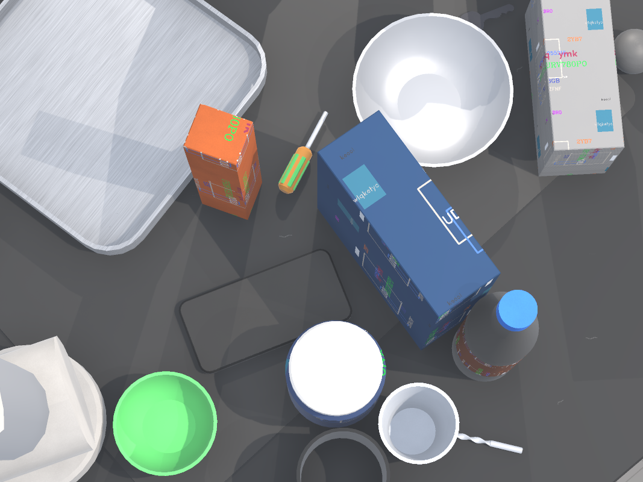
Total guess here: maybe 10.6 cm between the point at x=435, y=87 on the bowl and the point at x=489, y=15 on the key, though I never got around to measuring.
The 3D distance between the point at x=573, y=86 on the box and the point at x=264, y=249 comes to 32.2 cm.
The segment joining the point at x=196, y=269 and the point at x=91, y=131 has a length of 16.8 cm.
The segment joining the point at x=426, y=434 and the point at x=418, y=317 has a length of 14 cm.
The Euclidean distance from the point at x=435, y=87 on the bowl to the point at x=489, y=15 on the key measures 9.1 cm.
